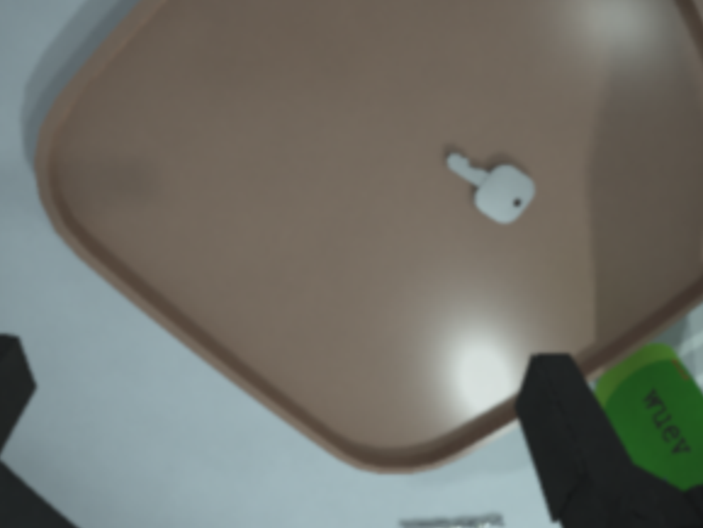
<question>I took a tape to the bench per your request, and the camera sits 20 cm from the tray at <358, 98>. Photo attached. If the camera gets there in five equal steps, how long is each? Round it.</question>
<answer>It works out to 4 cm.</answer>
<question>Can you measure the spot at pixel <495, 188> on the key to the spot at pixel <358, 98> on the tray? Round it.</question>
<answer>A straight line from the spot at pixel <495, 188> on the key to the spot at pixel <358, 98> on the tray would be 7 cm long.</answer>
